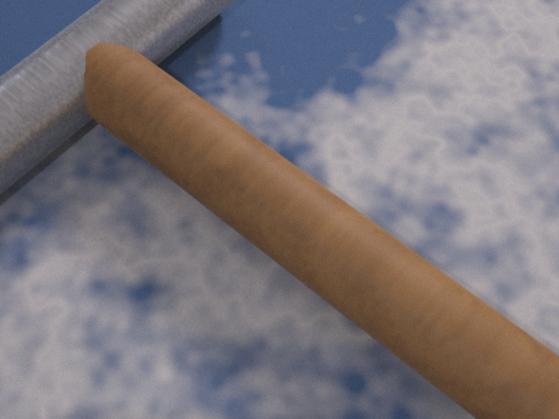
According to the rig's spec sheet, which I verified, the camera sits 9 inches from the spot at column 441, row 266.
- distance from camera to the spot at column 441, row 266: 9 inches
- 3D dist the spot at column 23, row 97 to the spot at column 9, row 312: 2.4 inches
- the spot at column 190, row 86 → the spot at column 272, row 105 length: 1.1 inches
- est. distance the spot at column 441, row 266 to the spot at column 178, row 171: 3.2 inches
